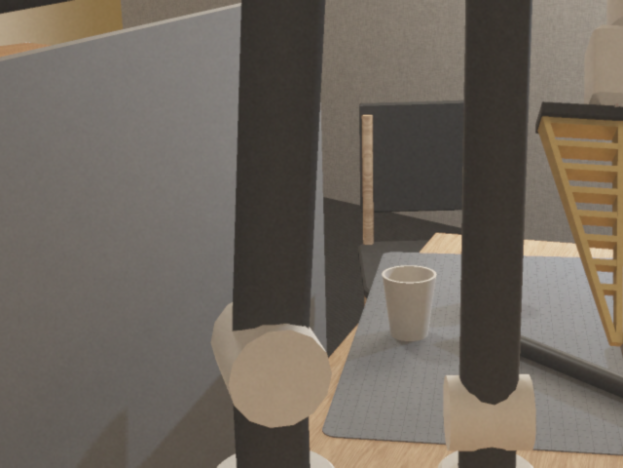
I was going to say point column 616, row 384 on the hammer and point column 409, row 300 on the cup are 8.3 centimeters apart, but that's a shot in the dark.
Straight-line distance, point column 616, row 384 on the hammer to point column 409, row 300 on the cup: 28.3 centimeters.
